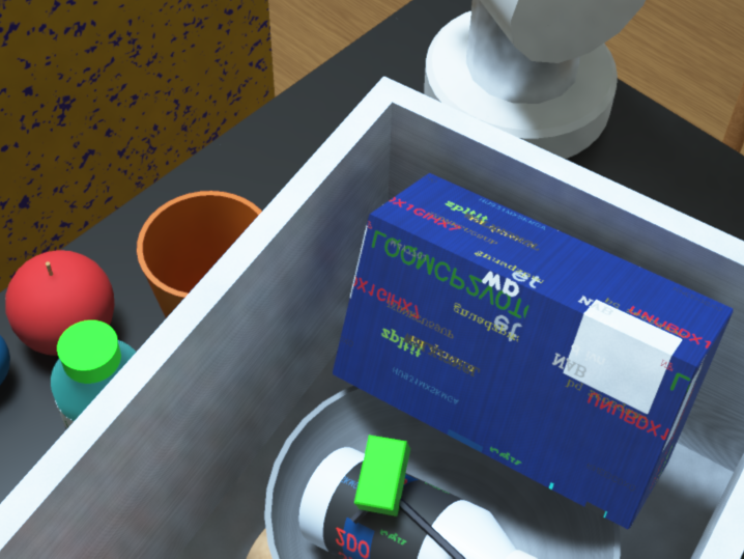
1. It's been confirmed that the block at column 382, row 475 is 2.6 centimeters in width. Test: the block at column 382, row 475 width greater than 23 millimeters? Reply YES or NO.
YES
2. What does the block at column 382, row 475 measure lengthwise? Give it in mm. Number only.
43
